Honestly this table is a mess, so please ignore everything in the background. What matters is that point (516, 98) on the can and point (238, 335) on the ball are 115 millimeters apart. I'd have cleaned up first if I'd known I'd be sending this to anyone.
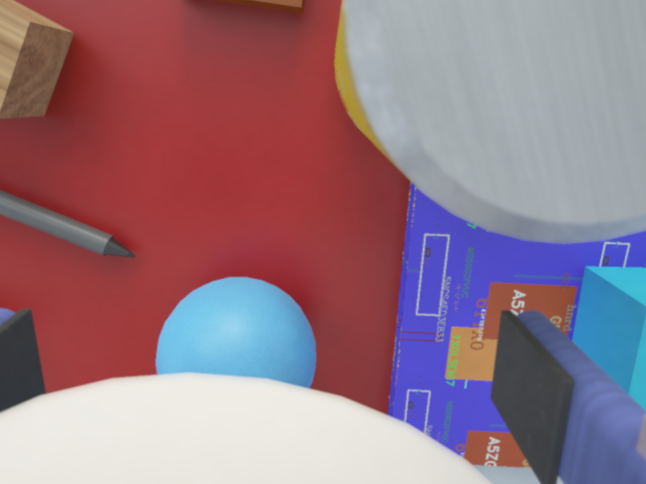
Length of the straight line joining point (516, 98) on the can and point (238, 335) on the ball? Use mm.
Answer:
115 millimeters
